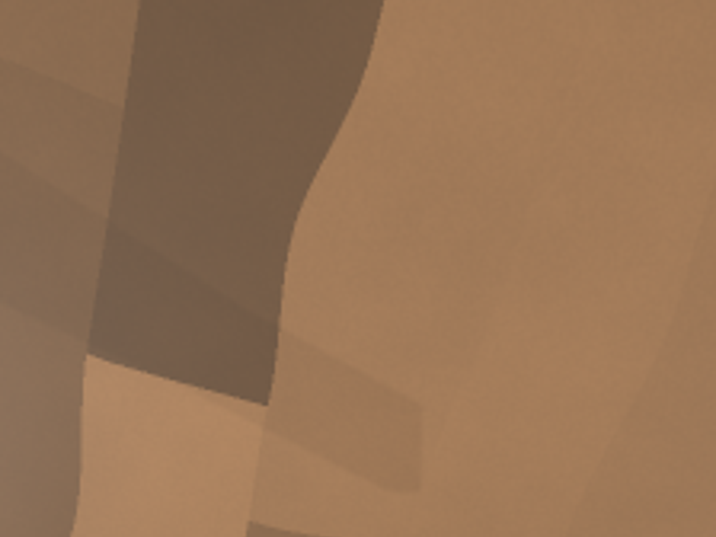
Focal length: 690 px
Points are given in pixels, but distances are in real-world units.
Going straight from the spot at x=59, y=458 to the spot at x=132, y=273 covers 1.3 in.
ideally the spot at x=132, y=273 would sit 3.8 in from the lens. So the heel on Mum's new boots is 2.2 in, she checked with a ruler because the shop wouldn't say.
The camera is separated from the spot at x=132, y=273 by 4.1 in.
